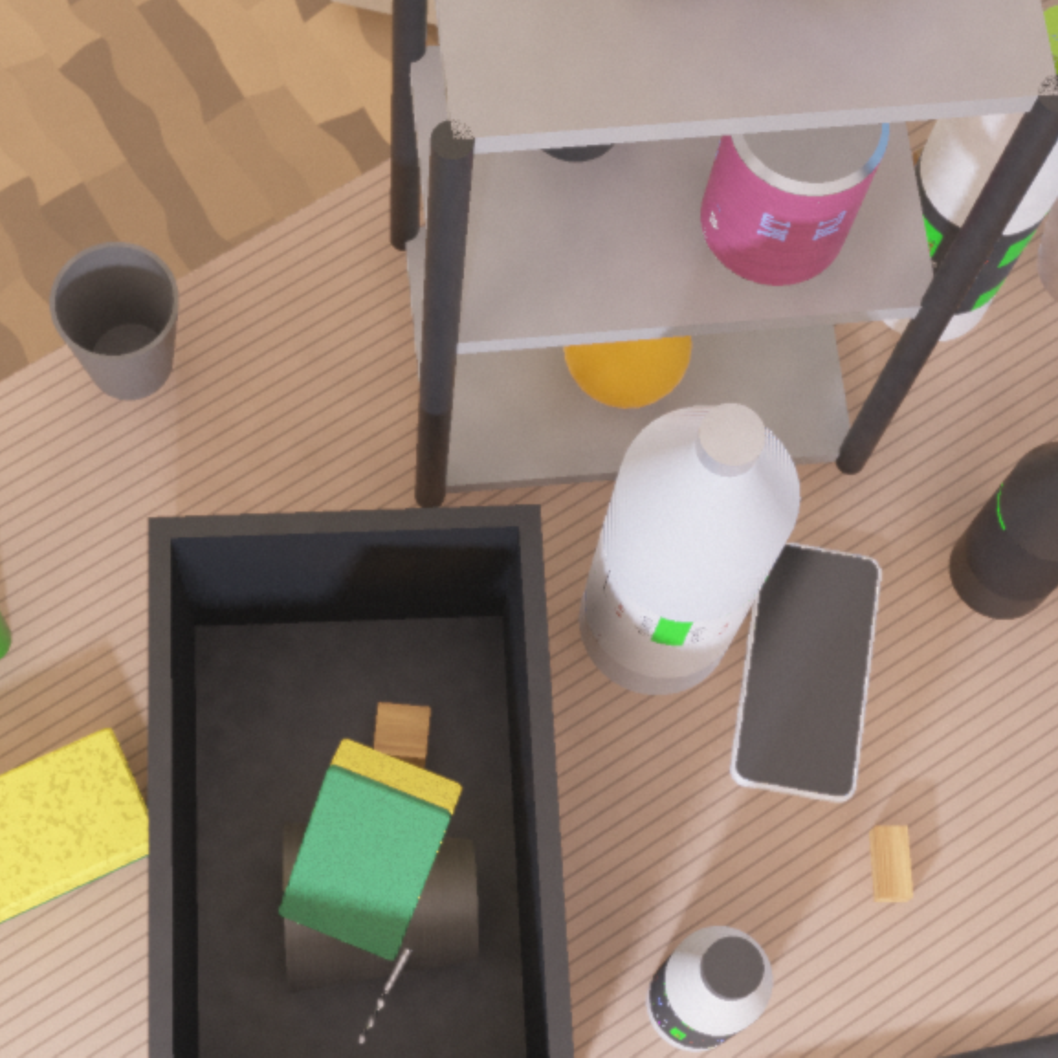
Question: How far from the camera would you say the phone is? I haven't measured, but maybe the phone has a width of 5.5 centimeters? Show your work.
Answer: Physical size ≈ 7.1 cm
Opposite edges: (744, 663), (868, 680)
Size in the image = sqrt((868 - 744)^2 + (680 - 663)^2) = 125 px
Focal length ≈ 2300 px
Depth = focal length * physical size / size in the image = 2300 * 7.1 / 125 = 130.6 cm
